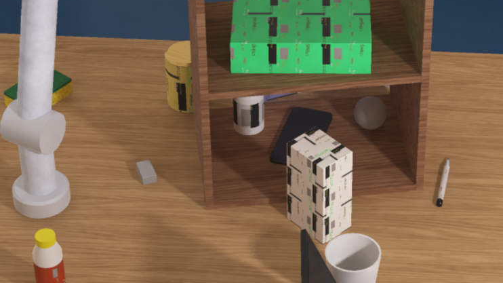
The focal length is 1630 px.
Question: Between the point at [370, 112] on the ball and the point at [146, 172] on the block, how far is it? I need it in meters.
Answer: ~0.39 meters

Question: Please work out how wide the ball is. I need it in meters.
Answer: ~0.06 meters

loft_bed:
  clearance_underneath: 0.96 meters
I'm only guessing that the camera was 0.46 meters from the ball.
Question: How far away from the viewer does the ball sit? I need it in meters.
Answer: ~2.77 meters

